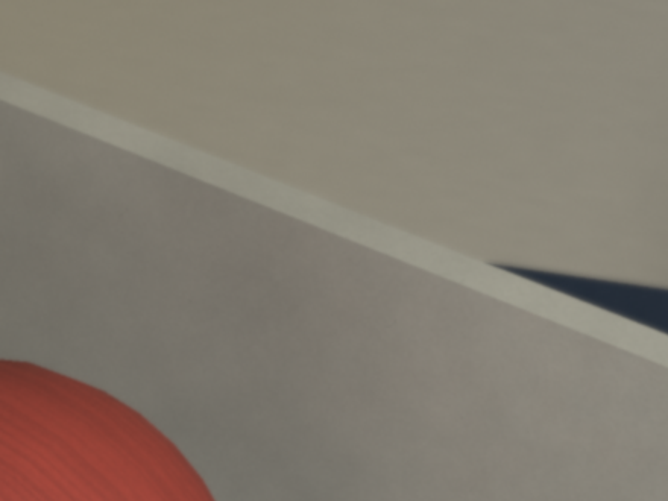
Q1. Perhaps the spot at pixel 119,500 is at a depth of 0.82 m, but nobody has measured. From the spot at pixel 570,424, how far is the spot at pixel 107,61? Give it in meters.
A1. 1.434 m

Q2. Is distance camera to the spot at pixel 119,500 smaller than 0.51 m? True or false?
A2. true

